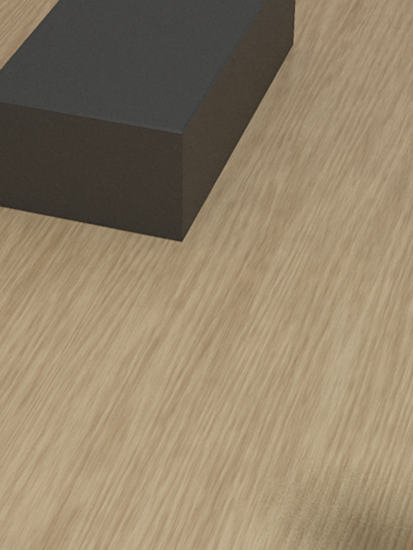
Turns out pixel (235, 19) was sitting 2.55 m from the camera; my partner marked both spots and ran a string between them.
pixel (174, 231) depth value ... 2.39 m
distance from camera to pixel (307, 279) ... 2.33 m
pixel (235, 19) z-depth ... 2.55 m
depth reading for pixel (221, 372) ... 2.16 m
